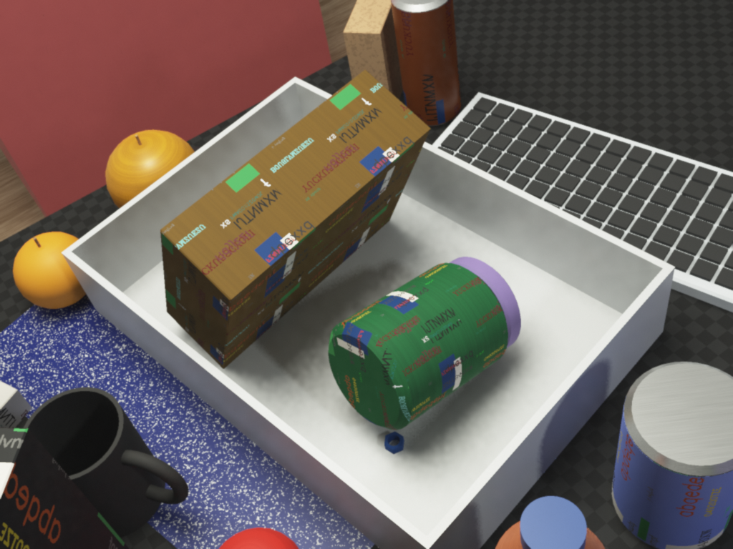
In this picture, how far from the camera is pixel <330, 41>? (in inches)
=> The distance between the lens and pixel <330, 41> is 90.2 inches.
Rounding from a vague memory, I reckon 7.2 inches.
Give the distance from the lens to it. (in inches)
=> Pixel <330, 41> sits 90.2 inches from the camera.
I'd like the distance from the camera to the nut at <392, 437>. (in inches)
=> Seen from the camera, the nut at <392, 437> lies at a depth of 25 inches.
